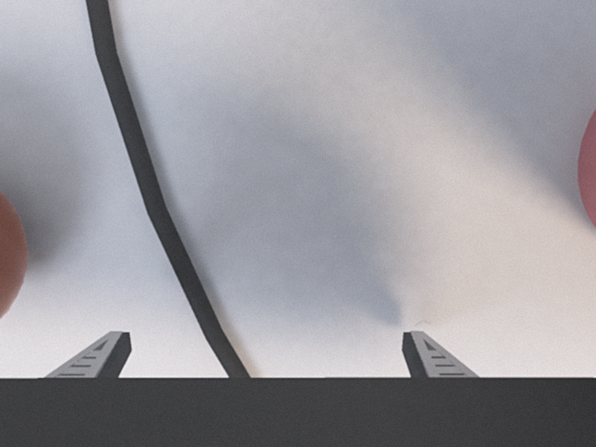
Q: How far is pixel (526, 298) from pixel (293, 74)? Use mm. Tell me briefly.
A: Approximately 81 millimetres.
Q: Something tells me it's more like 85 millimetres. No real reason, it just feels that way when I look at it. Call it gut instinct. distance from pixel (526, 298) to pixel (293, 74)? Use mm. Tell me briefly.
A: Estimated: 81 millimetres.
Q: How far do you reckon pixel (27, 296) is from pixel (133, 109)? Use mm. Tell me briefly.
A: I get 70 millimetres.
